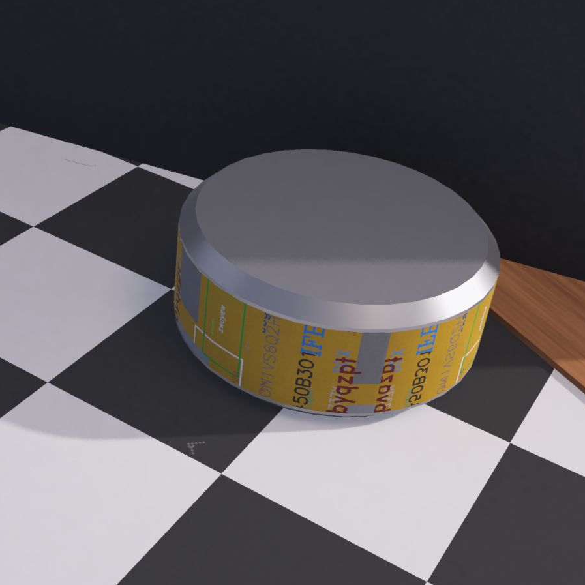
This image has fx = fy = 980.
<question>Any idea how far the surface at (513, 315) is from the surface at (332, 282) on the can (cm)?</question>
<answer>7.9 centimetres</answer>
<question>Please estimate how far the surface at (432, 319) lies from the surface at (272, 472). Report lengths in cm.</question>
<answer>5.2 centimetres</answer>
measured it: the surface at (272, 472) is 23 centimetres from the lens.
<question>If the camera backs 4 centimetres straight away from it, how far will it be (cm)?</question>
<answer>27 centimetres</answer>
